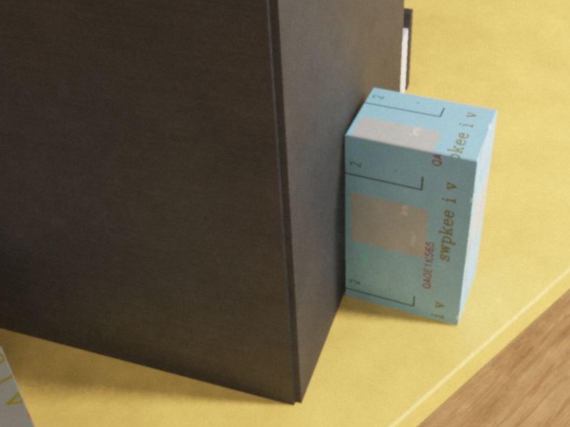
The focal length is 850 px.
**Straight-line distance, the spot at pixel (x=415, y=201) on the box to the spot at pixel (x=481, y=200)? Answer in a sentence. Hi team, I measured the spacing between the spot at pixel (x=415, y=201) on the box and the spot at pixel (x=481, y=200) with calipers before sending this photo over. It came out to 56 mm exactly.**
The vector from the spot at pixel (x=415, y=201) on the box to the spot at pixel (x=481, y=200) has a length of 56 mm.

